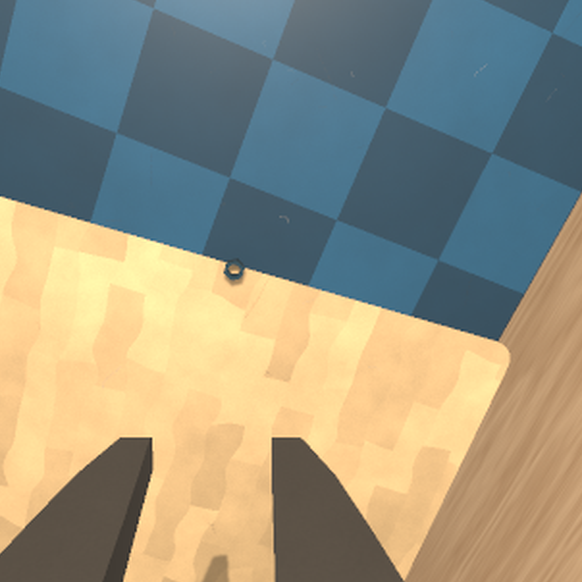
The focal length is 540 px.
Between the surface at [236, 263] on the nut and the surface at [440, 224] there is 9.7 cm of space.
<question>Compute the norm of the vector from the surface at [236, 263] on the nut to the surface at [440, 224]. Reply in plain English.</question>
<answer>Straight-line distance, the surface at [236, 263] on the nut to the surface at [440, 224]: 9.7 cm.</answer>
